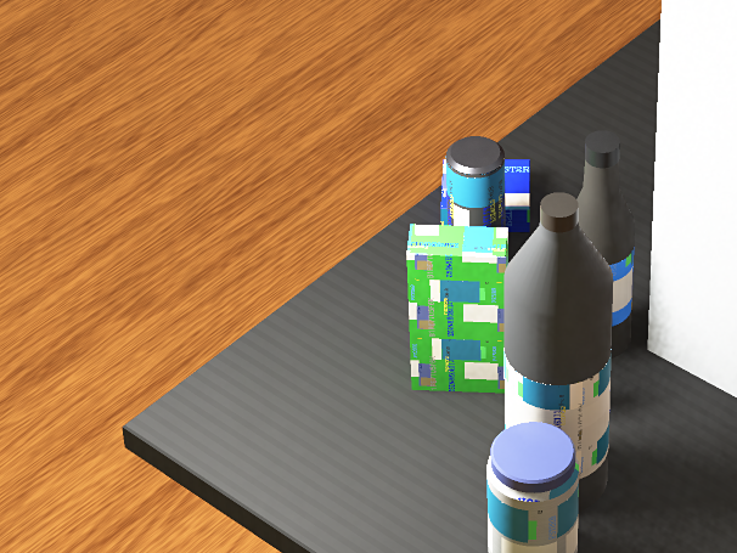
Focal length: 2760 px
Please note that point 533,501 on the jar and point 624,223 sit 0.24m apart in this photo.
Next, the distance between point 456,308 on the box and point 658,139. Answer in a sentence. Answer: It comes to 0.19m.
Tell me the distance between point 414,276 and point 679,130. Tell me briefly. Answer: 0.21m
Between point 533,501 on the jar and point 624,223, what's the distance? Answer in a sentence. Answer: The answer is 0.24m.
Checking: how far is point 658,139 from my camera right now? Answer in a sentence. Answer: That's 1.88m.
